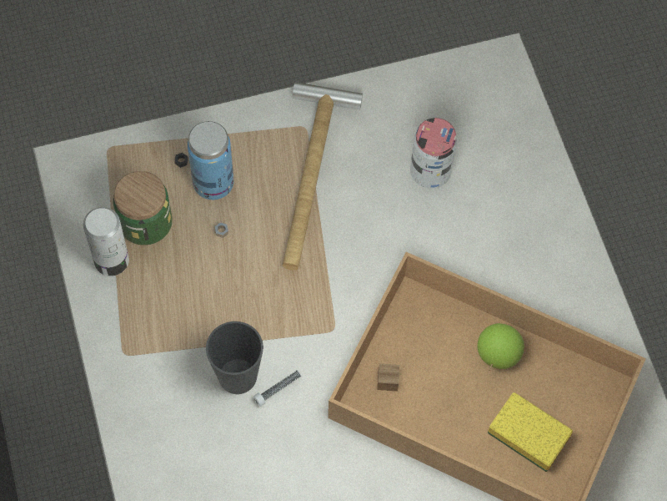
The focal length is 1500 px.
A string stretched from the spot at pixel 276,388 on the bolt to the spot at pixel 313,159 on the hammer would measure 1.2 feet.
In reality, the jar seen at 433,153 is 0.2 feet wide.
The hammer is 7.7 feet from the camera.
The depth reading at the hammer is 7.7 feet.
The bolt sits 7.2 feet from the camera.
